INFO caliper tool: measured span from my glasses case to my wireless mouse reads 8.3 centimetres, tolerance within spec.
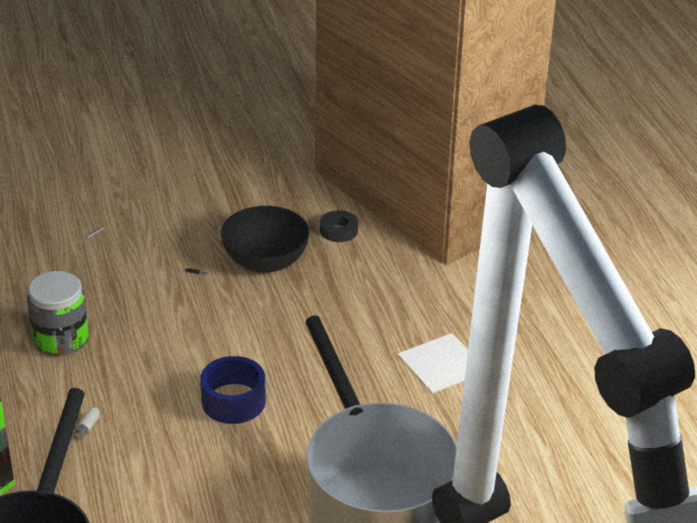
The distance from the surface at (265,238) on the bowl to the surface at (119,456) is 53 centimetres.
